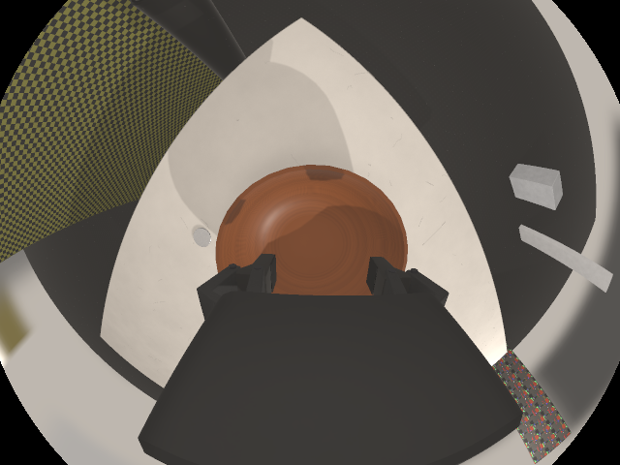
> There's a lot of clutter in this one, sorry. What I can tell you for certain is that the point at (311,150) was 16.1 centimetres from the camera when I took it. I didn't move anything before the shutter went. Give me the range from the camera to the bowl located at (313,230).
17.9 centimetres.
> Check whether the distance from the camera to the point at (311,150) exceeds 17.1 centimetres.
No.
